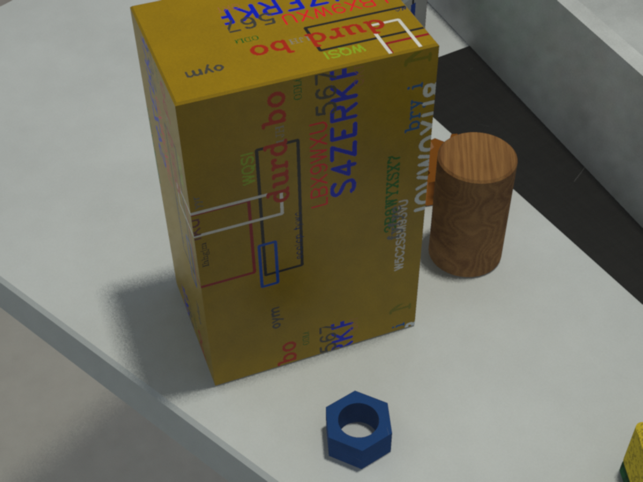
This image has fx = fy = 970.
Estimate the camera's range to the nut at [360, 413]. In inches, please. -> 15.9 inches
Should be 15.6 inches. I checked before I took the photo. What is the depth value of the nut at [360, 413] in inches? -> 15.6 inches
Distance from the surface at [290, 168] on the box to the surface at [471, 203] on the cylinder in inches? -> 4.3 inches
